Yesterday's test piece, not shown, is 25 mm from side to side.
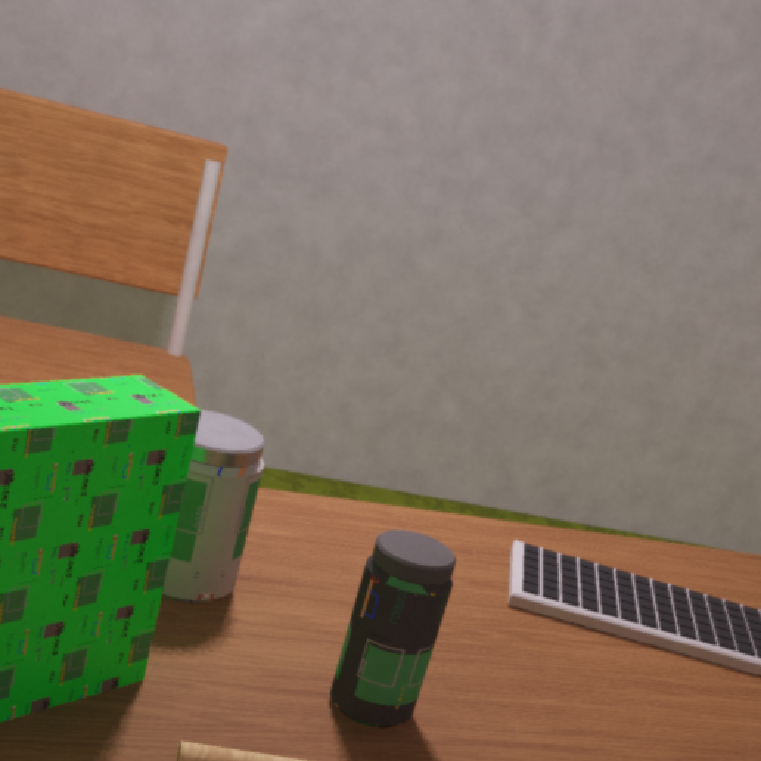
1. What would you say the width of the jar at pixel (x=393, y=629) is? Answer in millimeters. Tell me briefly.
Somewhere near 61 millimetres.
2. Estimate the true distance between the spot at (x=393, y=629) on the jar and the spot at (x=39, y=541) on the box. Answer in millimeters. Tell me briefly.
Estimated: 252 millimetres.
